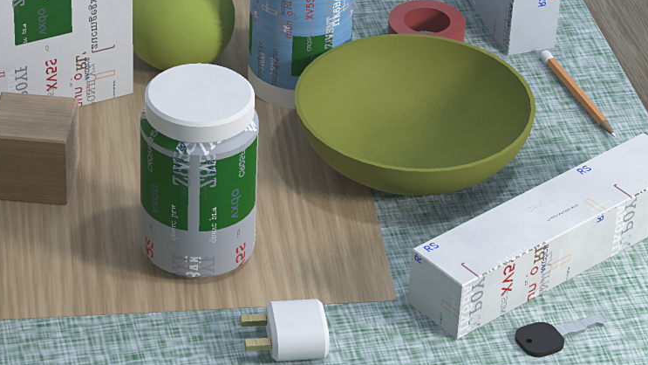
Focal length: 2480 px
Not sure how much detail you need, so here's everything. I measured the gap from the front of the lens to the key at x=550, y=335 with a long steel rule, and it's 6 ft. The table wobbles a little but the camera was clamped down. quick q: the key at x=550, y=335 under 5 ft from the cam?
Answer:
no
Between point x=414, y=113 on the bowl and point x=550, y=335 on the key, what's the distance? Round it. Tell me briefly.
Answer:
It comes to 1 ft.
